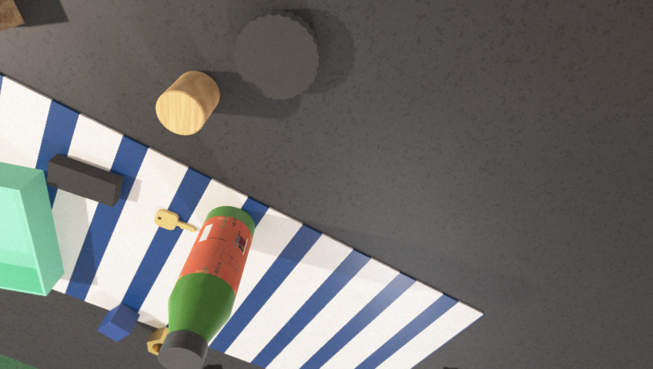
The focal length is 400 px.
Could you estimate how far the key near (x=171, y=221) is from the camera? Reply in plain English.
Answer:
Roughly 38 cm from the viewpoint.
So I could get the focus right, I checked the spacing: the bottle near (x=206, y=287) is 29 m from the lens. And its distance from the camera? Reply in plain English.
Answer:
I think there's been a mix-up: it looks like 29 cm, not 29 m.
